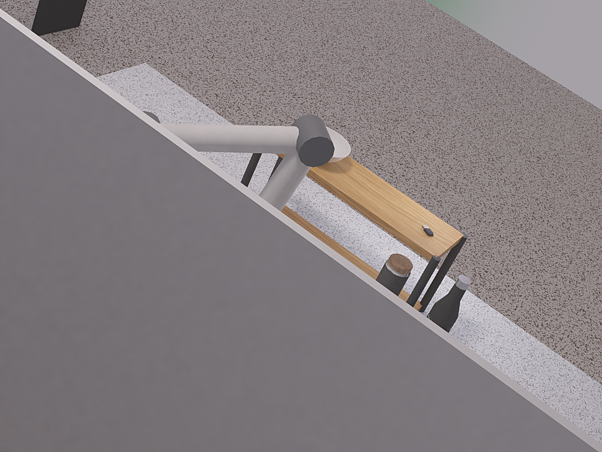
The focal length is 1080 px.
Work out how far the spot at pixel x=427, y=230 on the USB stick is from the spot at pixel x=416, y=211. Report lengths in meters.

0.08 m

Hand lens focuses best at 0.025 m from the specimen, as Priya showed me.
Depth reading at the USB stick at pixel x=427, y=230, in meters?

2.42 m

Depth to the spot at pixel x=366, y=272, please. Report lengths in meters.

2.61 m

